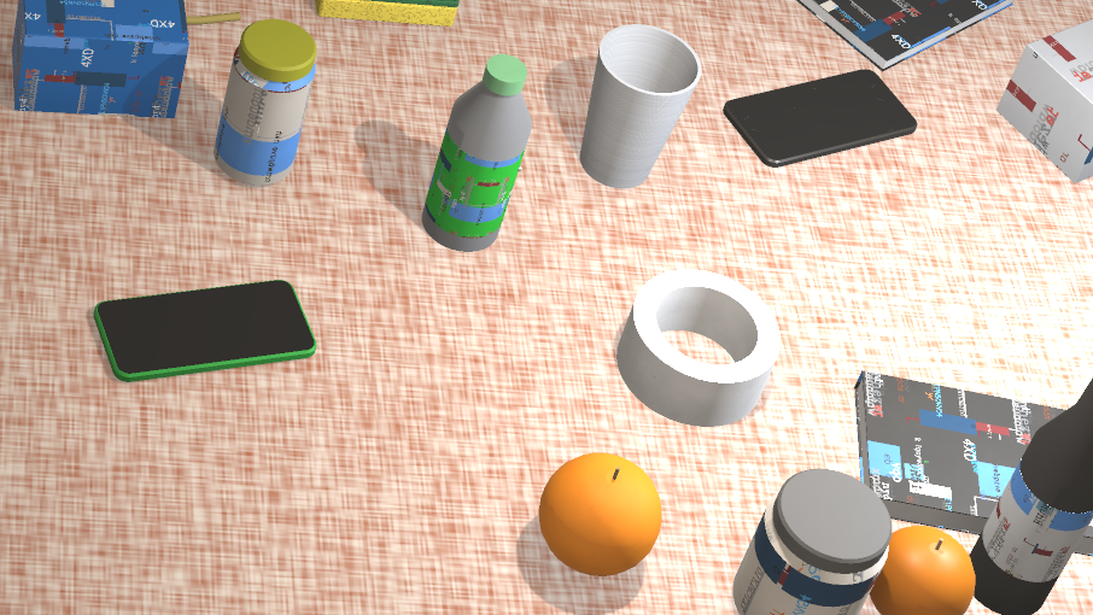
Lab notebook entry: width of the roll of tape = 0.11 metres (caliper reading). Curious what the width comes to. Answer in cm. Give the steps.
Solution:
Physical size ≈ 11.0 cm (given)
There's nothing to calculate: the width is 11.0 cm.
